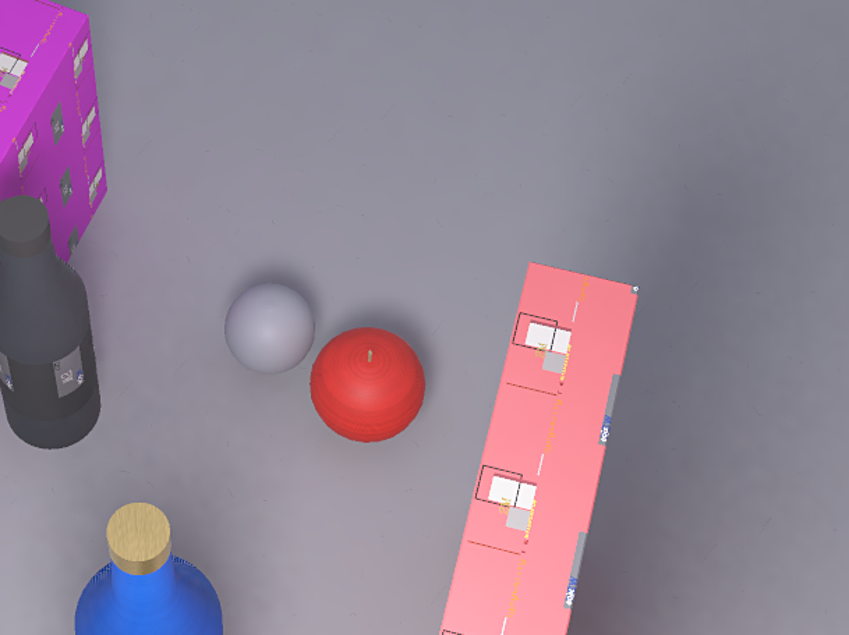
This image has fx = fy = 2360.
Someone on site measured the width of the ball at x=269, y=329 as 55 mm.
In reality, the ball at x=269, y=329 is 55 mm wide.
